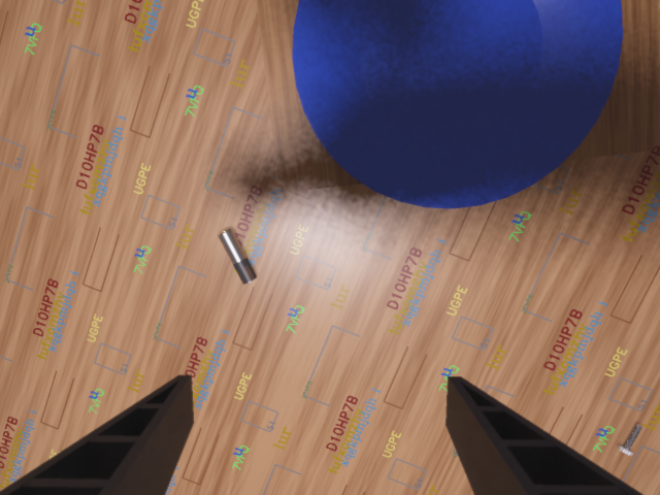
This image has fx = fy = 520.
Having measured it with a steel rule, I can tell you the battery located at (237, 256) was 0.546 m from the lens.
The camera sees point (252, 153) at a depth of 0.544 m.
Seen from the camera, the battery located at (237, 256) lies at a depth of 0.546 m.
